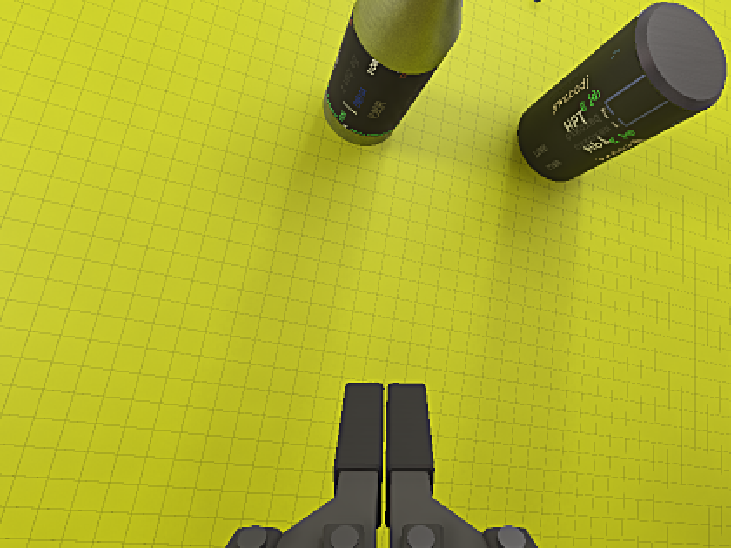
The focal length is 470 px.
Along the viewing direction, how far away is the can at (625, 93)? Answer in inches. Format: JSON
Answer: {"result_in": 9.8}
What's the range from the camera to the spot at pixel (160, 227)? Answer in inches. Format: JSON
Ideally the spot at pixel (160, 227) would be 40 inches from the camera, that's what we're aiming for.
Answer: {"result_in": 10.9}
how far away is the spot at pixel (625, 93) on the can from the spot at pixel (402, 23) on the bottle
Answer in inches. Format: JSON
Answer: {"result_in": 5.4}
